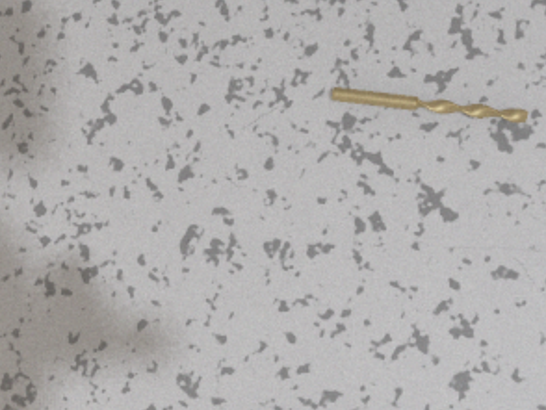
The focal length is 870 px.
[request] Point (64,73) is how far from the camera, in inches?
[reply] Estimated at 13 inches.
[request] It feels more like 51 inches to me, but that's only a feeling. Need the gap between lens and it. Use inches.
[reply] Point (64,73) sits about 13 inches away.
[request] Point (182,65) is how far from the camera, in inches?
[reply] Approximately 13 inches.
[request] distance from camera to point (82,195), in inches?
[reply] Roughly 13 inches from the viewpoint.
